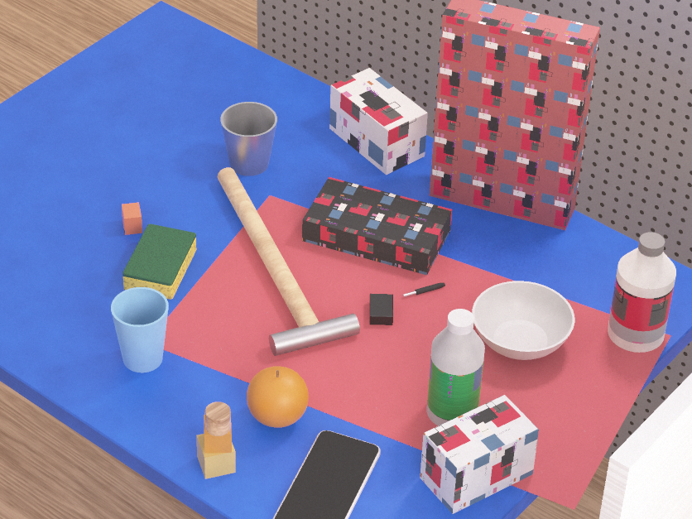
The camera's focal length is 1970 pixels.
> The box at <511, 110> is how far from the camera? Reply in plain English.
In camera coordinates, the box at <511, 110> has a depth of 2.5 metres.
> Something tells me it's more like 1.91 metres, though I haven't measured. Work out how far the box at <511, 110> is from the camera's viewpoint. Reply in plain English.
In camera coordinates, the box at <511, 110> has a depth of 2.5 metres.
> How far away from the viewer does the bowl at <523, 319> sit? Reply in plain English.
In camera coordinates, the bowl at <523, 319> has a depth of 2.46 metres.
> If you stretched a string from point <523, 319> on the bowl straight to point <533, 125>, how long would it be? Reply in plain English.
A string stretched from point <523, 319> on the bowl to point <533, 125> would measure 0.25 metres.
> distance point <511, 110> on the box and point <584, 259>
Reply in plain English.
Taking depth into account, point <511, 110> on the box and point <584, 259> are 0.22 metres apart.
